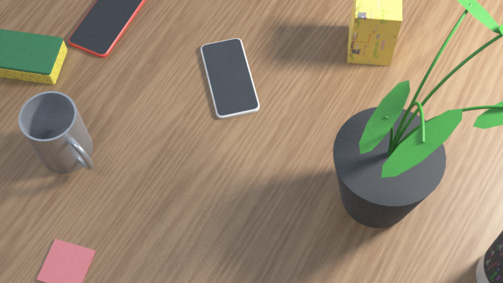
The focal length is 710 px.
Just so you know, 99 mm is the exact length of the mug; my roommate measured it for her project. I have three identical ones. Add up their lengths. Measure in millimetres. 297
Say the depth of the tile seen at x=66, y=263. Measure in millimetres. 777
